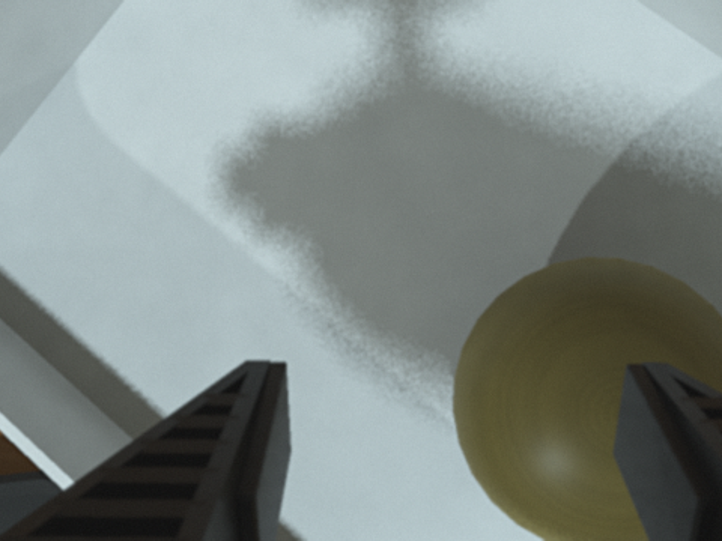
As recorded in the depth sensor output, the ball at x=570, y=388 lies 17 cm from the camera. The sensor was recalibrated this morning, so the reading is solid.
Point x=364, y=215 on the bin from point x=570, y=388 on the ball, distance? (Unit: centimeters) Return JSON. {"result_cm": 11}
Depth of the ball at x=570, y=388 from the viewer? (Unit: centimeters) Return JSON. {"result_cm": 17}
